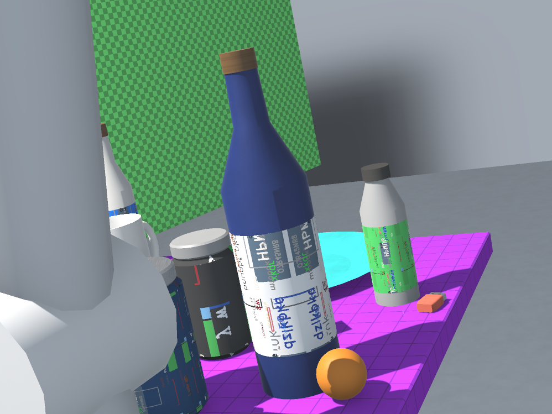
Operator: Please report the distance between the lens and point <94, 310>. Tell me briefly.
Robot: The camera is 48.7cm from point <94, 310>.
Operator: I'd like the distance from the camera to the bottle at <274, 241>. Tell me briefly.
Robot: 67.9cm from the camera.
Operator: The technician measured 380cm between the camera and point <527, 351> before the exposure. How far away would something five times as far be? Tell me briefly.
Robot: That comes to 1900cm.
